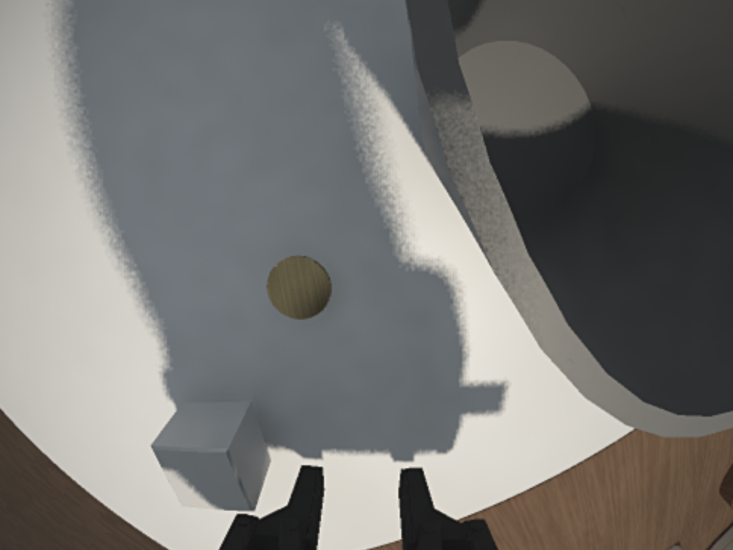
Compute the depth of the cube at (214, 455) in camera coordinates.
110 millimetres
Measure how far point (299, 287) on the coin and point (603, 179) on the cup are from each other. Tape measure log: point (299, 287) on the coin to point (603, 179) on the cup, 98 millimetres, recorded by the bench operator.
98 millimetres
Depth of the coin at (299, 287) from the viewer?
118 millimetres
